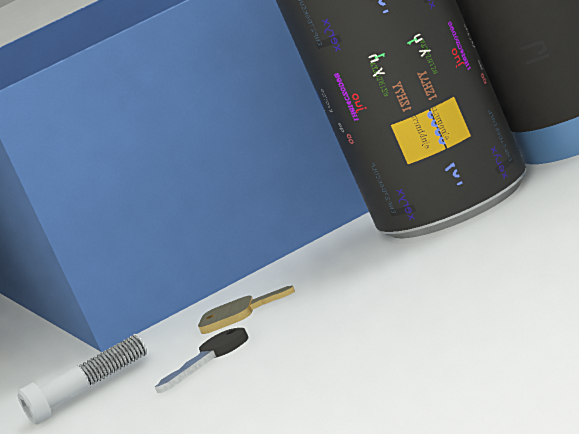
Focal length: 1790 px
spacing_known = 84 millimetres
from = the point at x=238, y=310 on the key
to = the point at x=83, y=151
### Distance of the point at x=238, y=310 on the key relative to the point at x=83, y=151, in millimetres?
84

